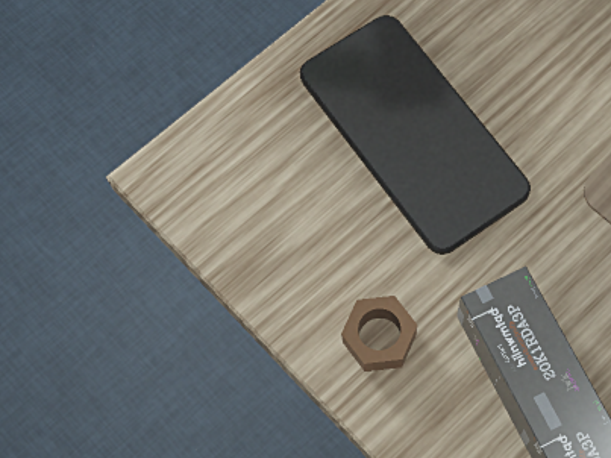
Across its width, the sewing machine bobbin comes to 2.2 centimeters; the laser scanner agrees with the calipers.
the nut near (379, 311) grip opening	4.3 centimeters
